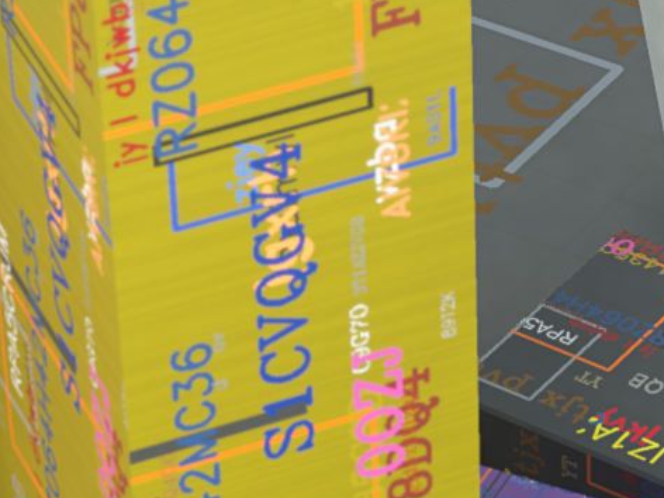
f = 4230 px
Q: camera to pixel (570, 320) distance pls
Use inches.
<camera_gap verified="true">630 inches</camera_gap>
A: Roughly 33.7 inches. The 630 inches figure must have the wrong number or unit.
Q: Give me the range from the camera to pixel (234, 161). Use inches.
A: approx. 22.1 inches
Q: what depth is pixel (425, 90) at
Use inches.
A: approx. 22.3 inches
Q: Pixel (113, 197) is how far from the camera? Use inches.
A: approx. 21.9 inches
